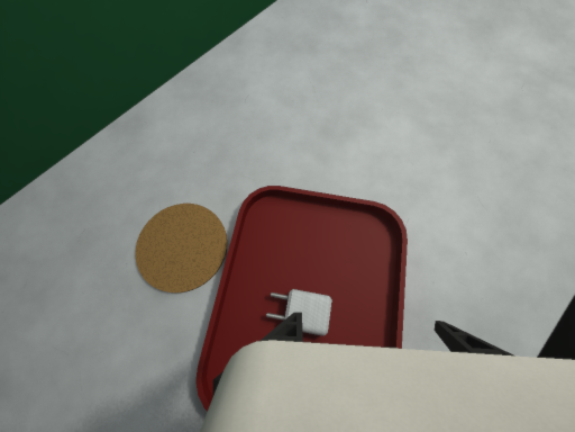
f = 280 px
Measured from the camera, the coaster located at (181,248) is 0.302m away.
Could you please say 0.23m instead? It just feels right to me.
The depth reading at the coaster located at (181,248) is 0.302m.
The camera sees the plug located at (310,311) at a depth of 0.26m.
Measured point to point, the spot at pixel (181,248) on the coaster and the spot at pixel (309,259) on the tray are 0.136m apart.
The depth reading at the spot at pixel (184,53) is 0.738m.
